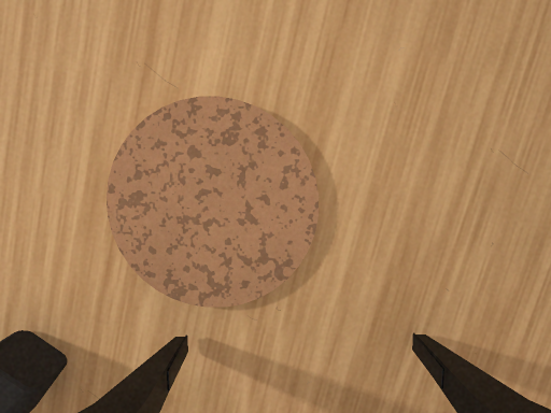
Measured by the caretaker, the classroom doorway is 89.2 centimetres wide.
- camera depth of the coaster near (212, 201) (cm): 13.6
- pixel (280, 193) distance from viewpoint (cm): 13.5
